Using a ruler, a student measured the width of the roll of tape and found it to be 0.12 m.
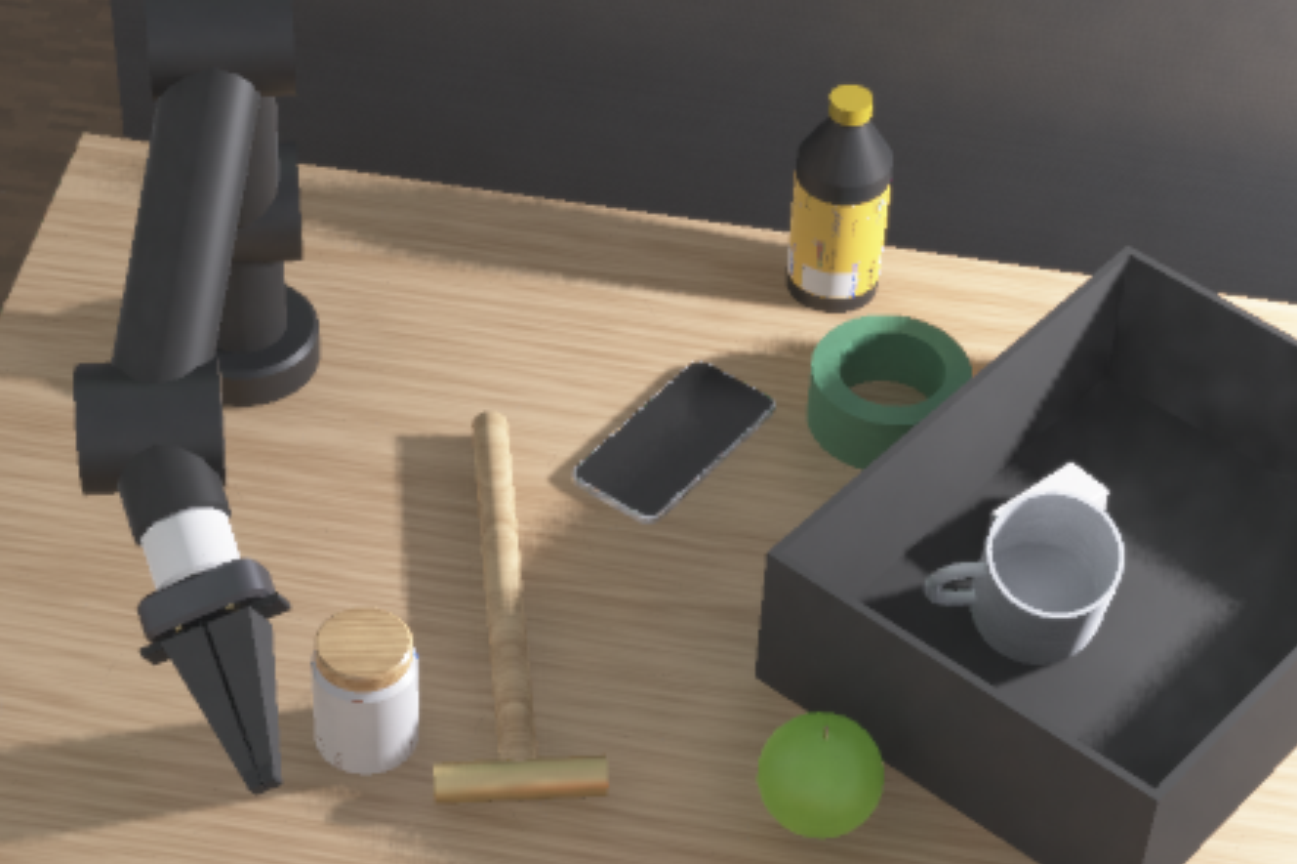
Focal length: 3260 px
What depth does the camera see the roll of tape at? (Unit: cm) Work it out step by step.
Real span ≈ 12.0 cm (your figure)
Edges: (811, 431), (934, 326)
Span in the image = √((934 − 811)² + (431 − 326)²) = 162 px
Distance from the camera = focal length × real span ÷ span in the image = 3260 × 12.0 ÷ 162 = 241.5 cm
